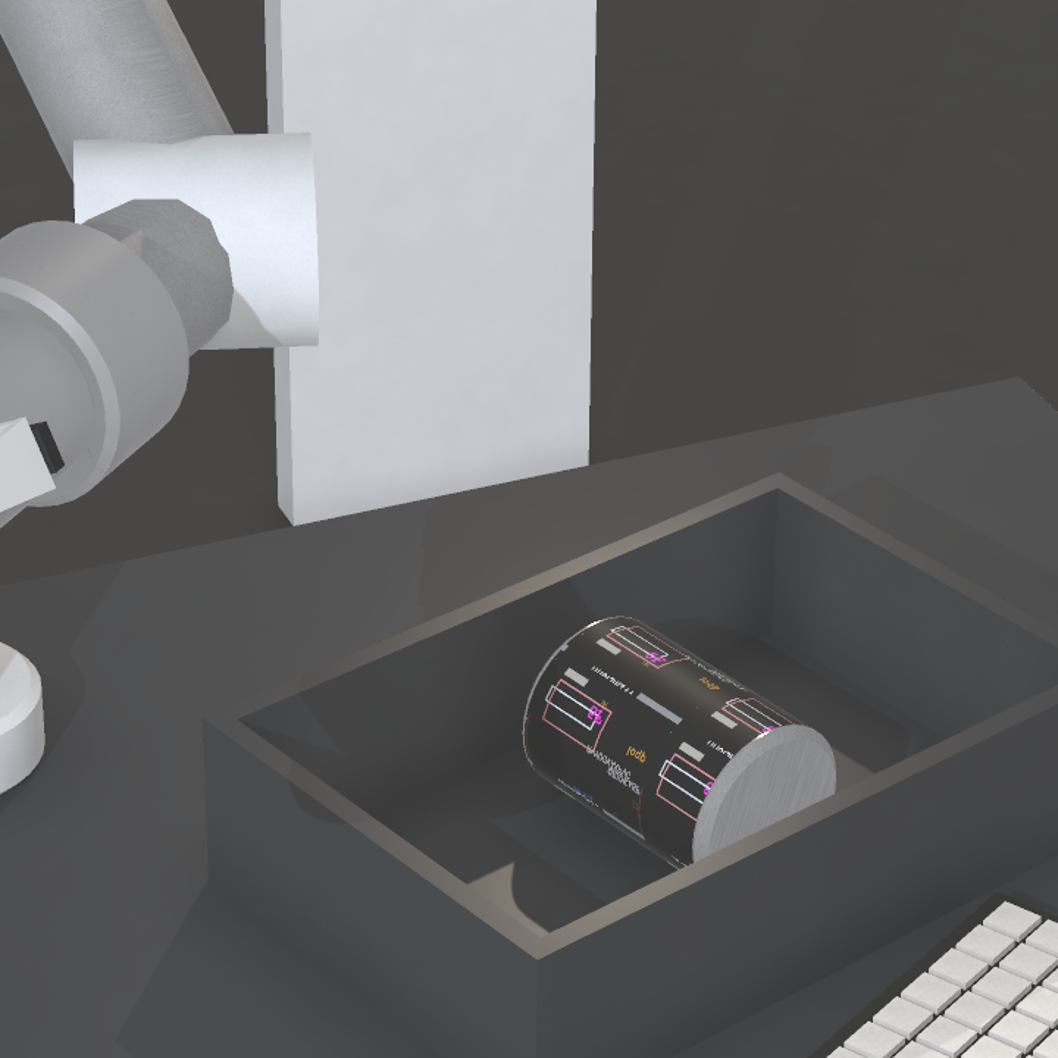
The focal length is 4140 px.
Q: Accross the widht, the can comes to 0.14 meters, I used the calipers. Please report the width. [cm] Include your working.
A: True size ≈ 14.0 cm, as given
So the width is 14.0 cm.
